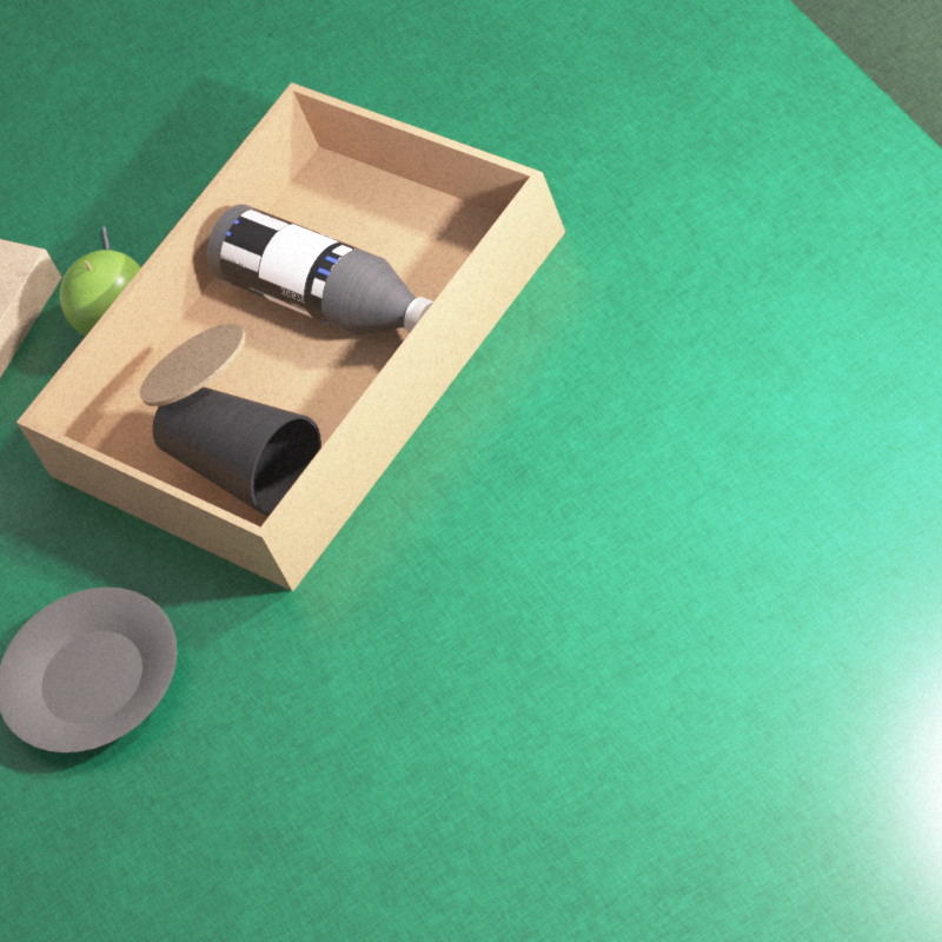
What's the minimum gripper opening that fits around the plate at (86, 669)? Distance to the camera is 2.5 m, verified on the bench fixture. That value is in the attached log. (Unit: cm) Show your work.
Distance from the camera ≈ 250.0 cm (given)
Opposite edges: (9, 727), (163, 612)
Apparent size = √((163 - 9)² + (727 - 612)²) = 192 px
Focal length ≈ 3260 px
Actual size = distance from the camera · apparent size / focal length = 250.0 · 192 / 3260 = 14.7 cm
